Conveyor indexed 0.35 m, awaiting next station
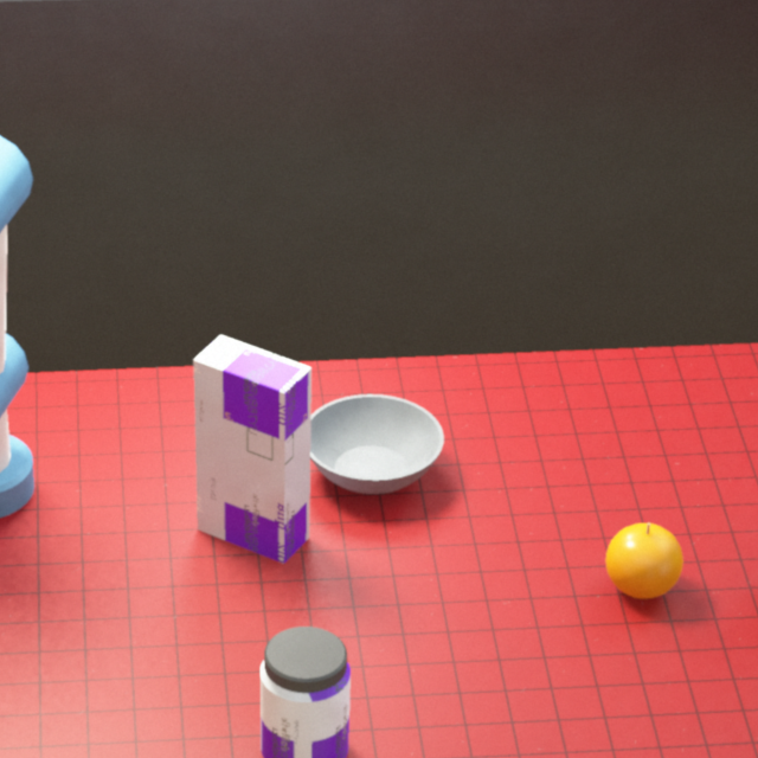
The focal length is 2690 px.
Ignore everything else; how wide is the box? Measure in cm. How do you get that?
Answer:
Distance from the camera ≈ 223.7 cm
Edges: (196, 449), (309, 449)
Size in the image = 309 - 196 = 113 px
Real size = distance from the camera × size in the image / focal length = 223.7 × 113 / 2690 = 9.4 cm
